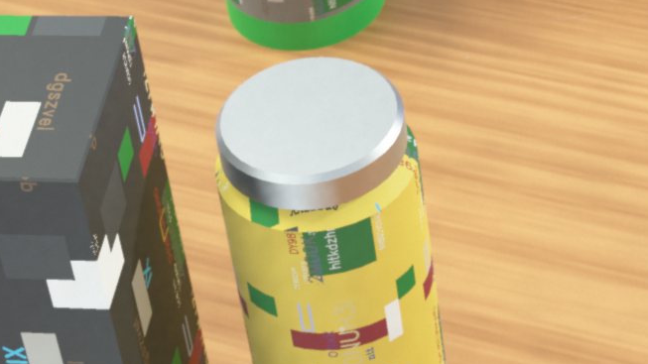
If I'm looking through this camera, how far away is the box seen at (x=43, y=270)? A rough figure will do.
82 cm
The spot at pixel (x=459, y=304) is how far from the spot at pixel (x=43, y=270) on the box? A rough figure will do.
23 cm
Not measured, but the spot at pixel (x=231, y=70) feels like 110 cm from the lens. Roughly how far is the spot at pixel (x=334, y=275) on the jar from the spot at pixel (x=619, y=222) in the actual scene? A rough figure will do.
20 cm
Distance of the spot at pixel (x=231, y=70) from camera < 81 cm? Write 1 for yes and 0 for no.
0
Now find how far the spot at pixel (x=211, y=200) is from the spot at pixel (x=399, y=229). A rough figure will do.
21 cm
